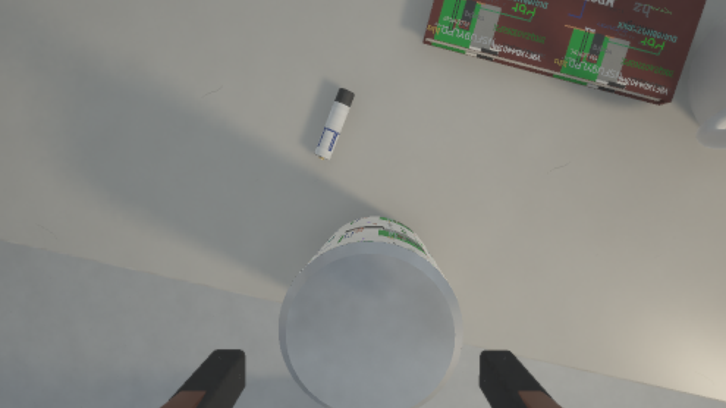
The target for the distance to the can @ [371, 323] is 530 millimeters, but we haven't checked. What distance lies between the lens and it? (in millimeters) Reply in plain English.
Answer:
That's 147 millimeters.
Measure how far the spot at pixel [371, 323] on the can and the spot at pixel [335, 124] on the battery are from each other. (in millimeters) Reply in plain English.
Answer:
About 136 millimeters, straight-line.
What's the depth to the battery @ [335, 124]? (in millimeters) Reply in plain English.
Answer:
Roughly 242 millimeters.
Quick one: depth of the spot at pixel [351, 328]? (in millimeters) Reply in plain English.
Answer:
Roughly 148 millimeters.
